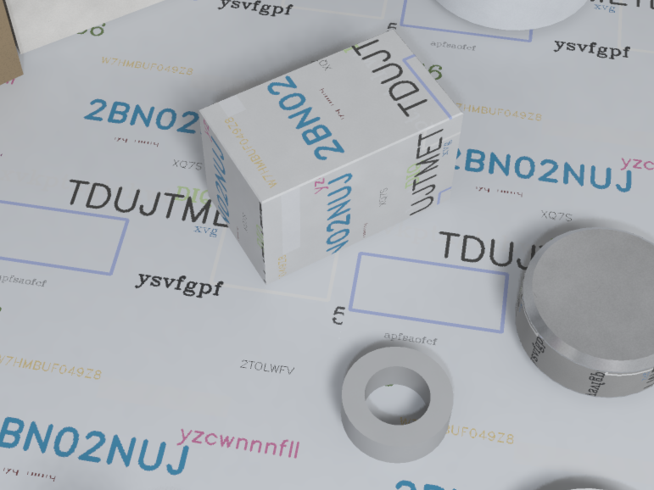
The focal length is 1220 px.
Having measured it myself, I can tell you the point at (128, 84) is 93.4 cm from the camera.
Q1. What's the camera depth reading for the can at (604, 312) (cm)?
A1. 77.2 cm

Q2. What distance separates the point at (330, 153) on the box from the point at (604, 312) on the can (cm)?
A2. 20 cm

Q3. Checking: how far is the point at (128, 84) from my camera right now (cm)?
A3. 93.4 cm

